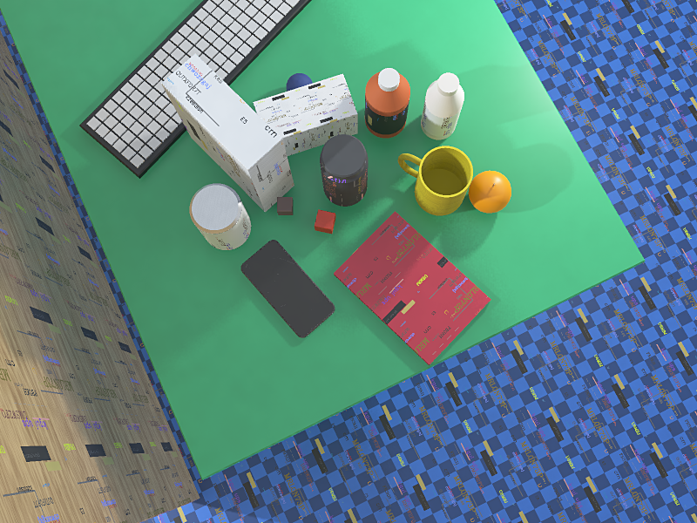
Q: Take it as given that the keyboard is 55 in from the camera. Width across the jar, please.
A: 2.8 in.
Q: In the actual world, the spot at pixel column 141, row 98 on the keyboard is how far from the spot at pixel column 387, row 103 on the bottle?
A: 17.5 in.
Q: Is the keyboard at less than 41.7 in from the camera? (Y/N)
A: N.
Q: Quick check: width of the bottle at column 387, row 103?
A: 2.7 in.
